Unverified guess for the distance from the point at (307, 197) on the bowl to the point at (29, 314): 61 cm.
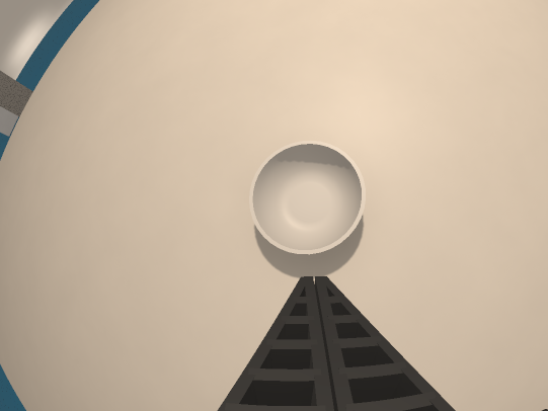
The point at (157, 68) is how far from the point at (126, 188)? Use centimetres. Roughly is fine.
17

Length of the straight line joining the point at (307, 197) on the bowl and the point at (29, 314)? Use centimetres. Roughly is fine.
47

